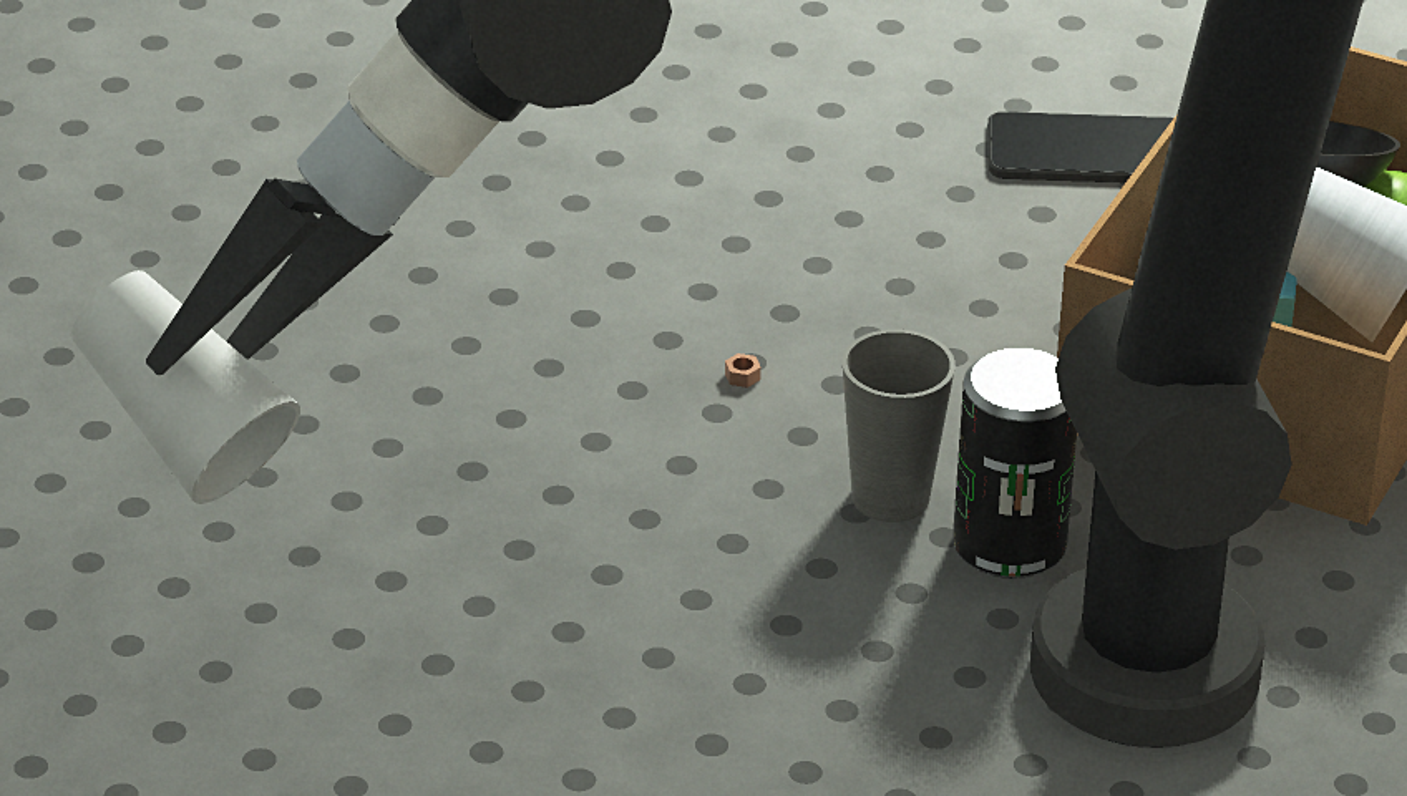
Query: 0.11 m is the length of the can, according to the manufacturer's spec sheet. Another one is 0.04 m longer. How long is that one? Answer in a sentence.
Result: It works out to 0.15 m.
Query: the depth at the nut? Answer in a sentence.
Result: Relative to the camera, the nut sits at a depth of 2.27 m.
